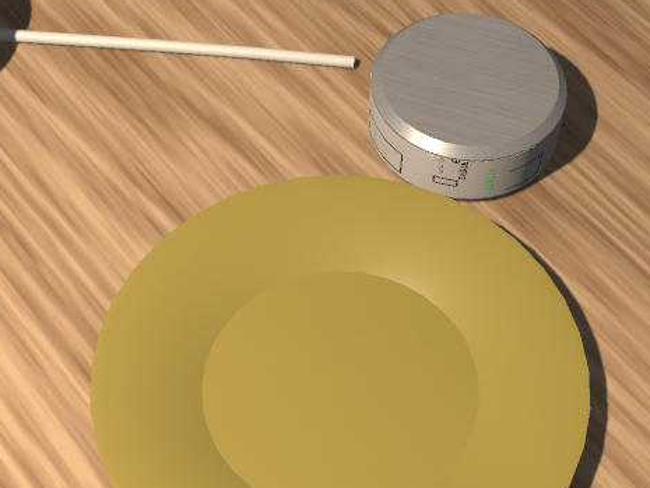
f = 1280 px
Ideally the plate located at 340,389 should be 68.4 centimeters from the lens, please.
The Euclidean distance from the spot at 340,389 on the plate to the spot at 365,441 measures 2.4 centimeters.
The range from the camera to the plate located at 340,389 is 49.5 centimeters.
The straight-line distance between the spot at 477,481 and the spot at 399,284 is 9.3 centimeters.
